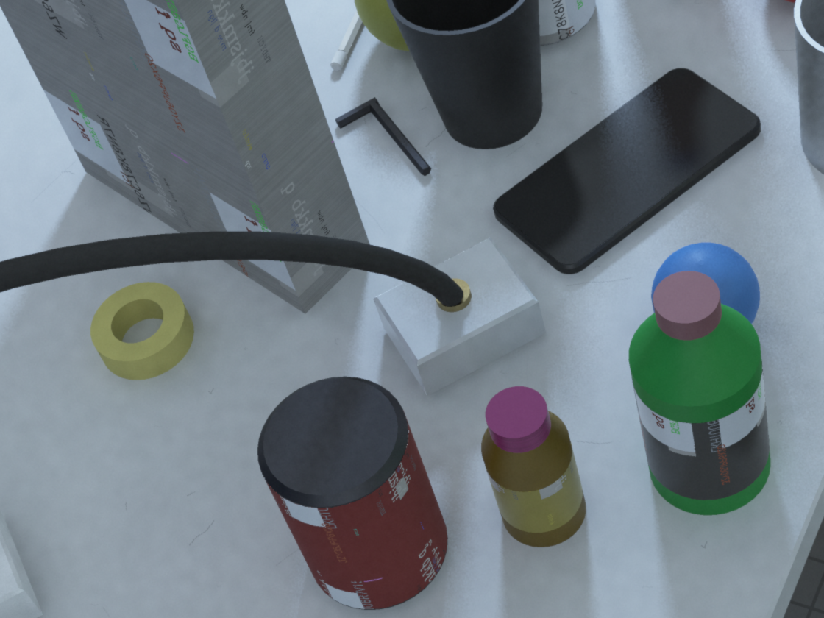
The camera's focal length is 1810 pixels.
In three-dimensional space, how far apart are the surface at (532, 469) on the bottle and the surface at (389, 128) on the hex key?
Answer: Around 12.5 inches
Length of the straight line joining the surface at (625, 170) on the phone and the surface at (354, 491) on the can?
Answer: Around 12.3 inches
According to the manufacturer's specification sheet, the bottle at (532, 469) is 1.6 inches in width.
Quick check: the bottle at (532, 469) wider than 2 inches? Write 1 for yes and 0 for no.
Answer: 0
